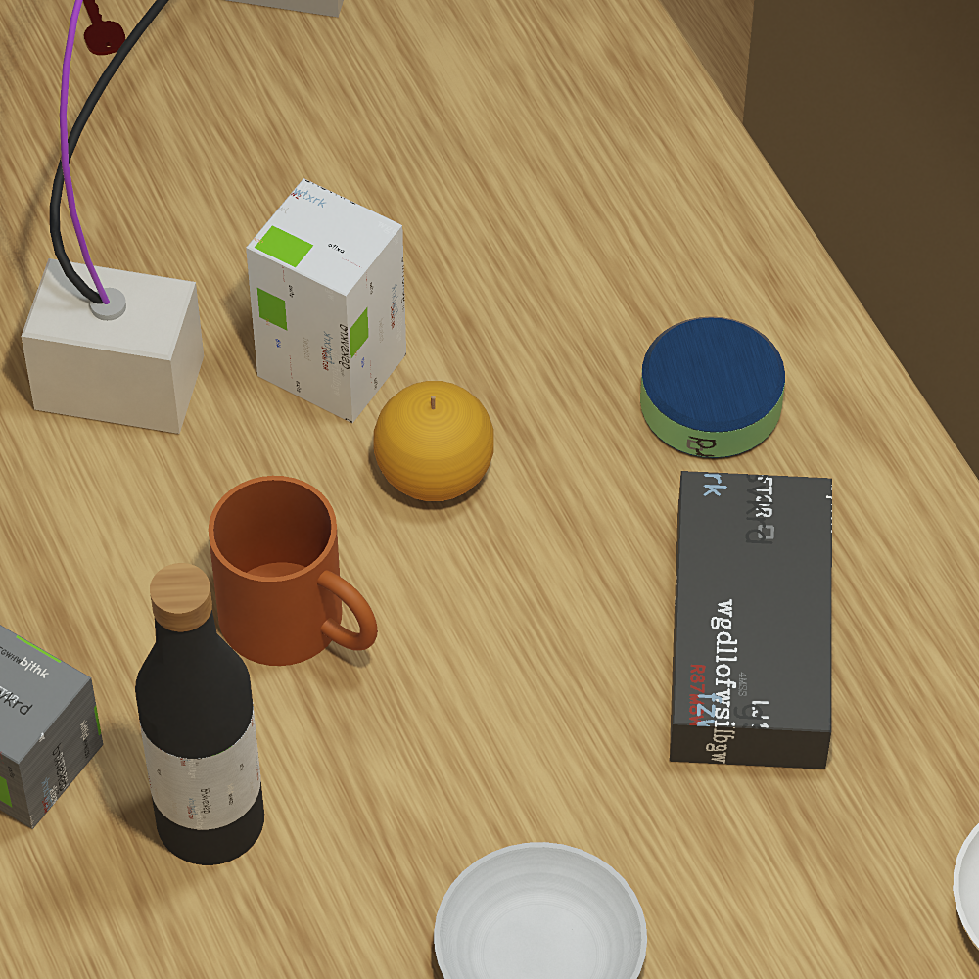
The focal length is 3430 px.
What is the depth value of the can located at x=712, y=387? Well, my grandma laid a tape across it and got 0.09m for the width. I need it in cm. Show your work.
Actual size ≈ 9.0 cm (your figure)
Opposite edges: (642, 381), (783, 393)
Size in pixels = √((783 − 642)² + (393 − 381)²) = 142 px
Depth = focal length × actual size ÷ size in pixels = 3430 × 9.0 ÷ 142 = 217.4 cm
